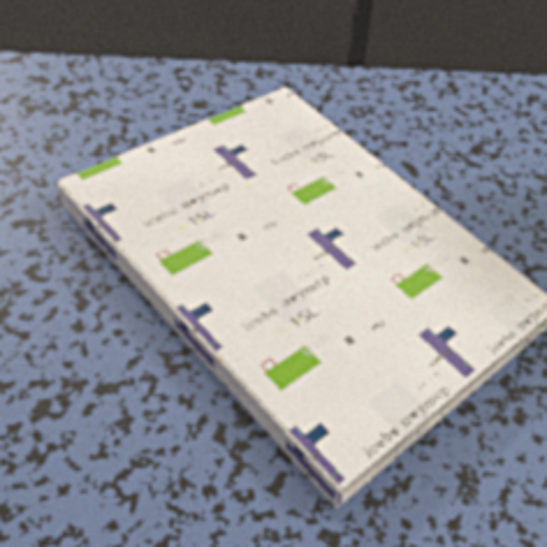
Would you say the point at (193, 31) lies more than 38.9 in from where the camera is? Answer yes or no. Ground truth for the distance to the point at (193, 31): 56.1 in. yes
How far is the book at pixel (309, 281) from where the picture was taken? about 10.4 in
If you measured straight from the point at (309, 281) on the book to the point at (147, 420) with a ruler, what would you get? about 2.7 in
